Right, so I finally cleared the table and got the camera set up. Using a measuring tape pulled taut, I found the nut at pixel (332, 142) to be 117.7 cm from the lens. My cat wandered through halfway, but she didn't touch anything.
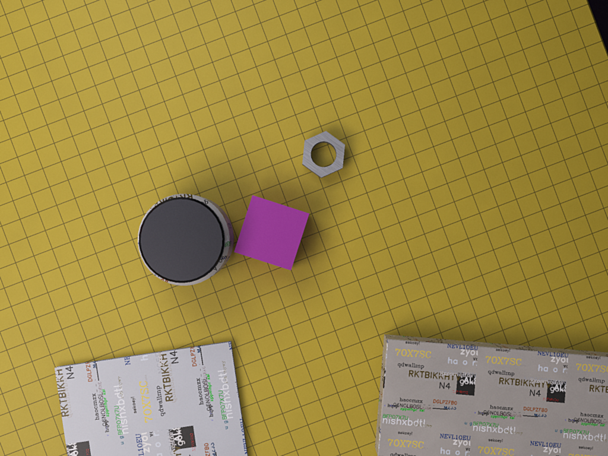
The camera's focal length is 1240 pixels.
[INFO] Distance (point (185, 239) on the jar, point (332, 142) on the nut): 17.7 cm
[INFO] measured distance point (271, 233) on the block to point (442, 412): 23 cm
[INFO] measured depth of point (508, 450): 115.1 cm
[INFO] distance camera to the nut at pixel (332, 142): 117.7 cm
